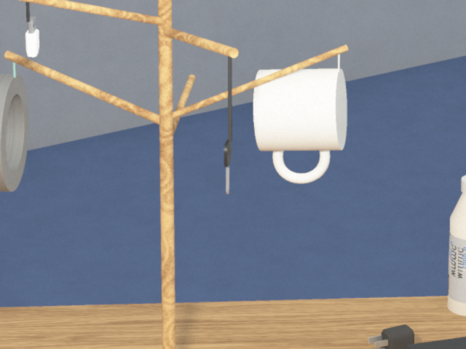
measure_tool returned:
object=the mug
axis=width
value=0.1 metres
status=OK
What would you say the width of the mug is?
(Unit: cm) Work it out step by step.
Physical size ≈ 10.0 cm (as stated)
Answer: 10.0 cm
